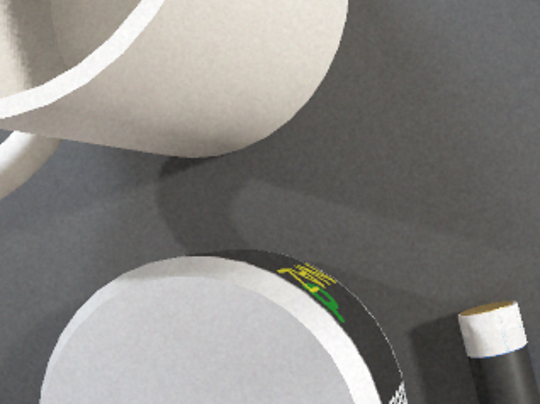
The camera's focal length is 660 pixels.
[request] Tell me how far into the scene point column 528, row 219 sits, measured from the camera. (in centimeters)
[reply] 15.3 centimeters
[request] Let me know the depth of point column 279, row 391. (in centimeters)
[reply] 13.8 centimeters
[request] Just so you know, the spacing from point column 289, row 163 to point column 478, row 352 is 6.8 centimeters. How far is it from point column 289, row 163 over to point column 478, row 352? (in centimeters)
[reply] 6.8 centimeters
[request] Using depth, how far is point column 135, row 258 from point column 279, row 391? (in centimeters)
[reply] 6.9 centimeters
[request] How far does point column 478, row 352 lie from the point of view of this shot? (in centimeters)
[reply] 14.5 centimeters
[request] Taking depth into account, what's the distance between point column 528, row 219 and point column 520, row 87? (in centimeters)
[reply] 3.2 centimeters
